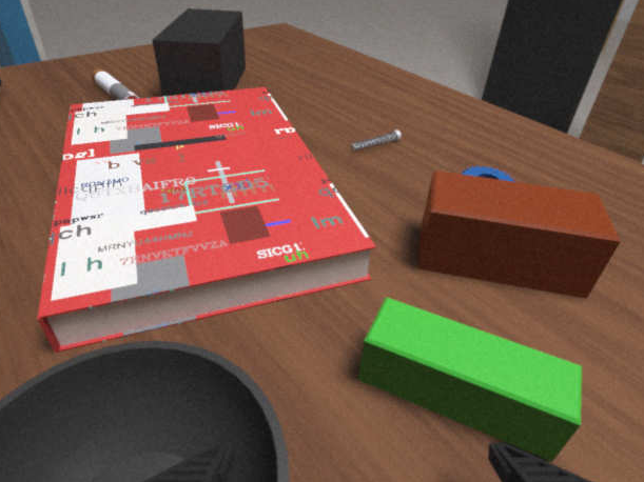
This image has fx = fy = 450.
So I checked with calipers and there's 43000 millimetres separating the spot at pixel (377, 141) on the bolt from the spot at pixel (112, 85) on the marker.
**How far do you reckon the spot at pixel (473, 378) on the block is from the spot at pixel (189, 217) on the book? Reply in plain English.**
About 154 millimetres.

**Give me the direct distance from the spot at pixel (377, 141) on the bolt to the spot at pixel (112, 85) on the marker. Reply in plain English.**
43000 millimetres can't be right. It looks like about 234 millimetres.

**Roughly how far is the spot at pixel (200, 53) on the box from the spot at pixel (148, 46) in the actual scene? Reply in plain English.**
They're about 196 millimetres apart.

